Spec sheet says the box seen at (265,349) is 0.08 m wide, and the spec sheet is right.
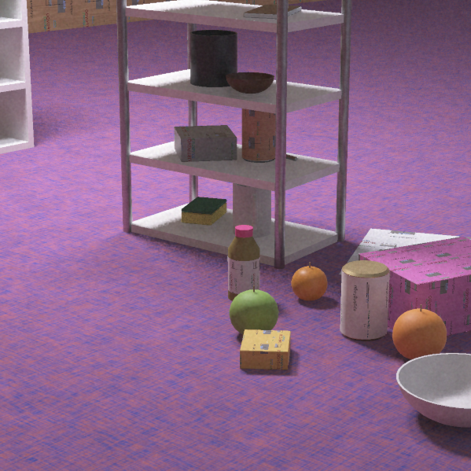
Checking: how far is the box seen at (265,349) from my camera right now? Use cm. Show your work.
True size = 8.0 cm, as given
Edges: (241, 349), (289, 350)
Size in pixels = sqrt((289 - 241)**2 + (350 - 349)**2) = 48 px
Focal length ~ 1170 px
Depth = focal length * true size / size in pixels = 1170 * 8.0 / 48 = 195.0 cm
